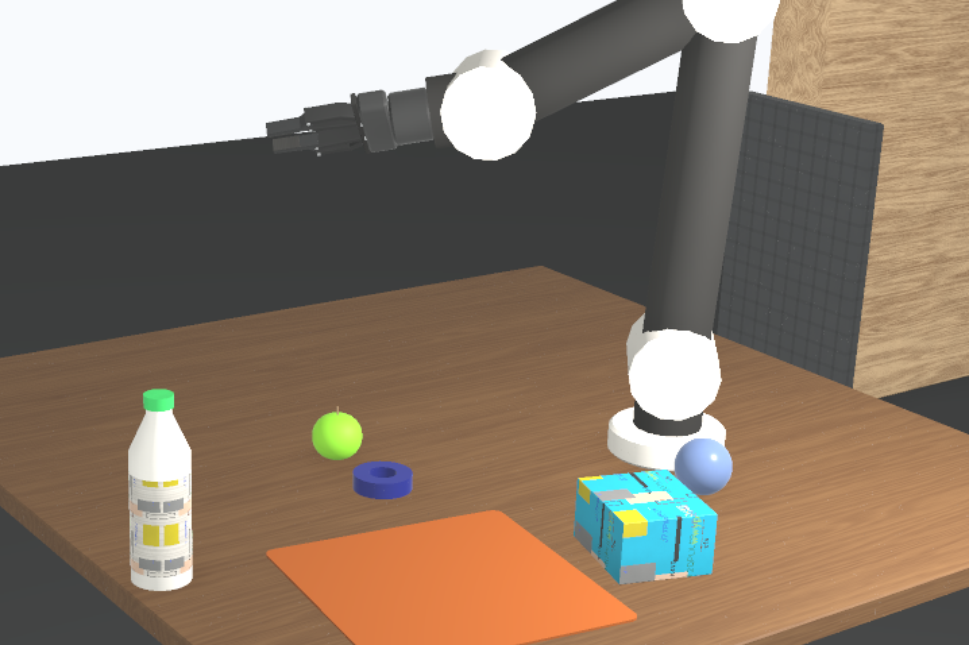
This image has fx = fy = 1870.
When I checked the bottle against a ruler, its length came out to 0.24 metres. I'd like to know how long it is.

0.24 metres

